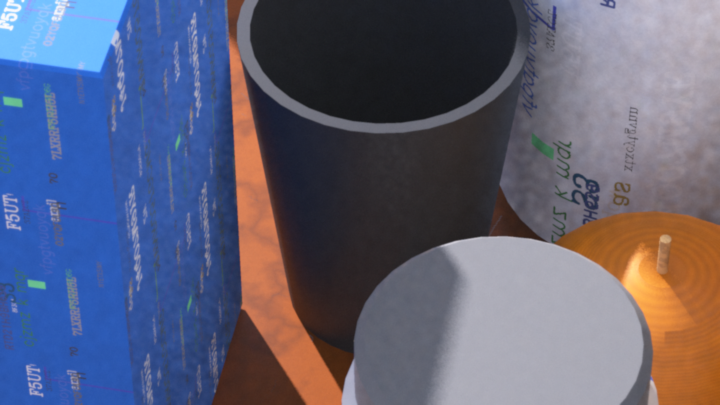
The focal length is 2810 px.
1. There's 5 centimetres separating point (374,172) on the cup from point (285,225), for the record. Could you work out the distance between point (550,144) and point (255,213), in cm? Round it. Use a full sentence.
Taking depth into account, point (550,144) and point (255,213) are 10 centimetres apart.
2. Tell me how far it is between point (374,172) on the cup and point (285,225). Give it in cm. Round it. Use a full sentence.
From point (374,172) on the cup to point (285,225) it is 5 centimetres.
